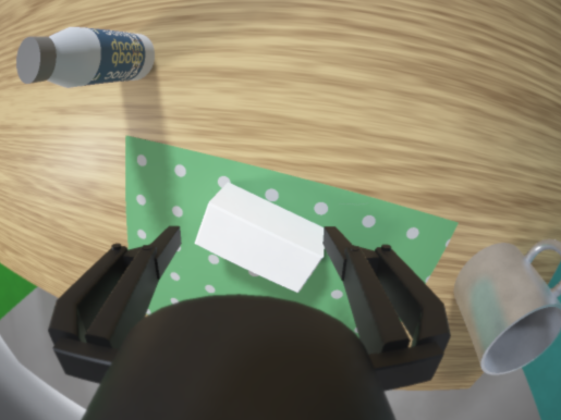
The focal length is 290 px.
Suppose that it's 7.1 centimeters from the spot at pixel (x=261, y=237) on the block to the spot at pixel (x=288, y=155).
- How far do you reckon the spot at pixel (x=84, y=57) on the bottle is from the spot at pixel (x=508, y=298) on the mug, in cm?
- 35.7 centimeters
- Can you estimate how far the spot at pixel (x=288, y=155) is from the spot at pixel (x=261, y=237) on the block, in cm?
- 7.1 centimeters
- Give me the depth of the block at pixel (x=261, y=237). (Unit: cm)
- 21.6 centimeters
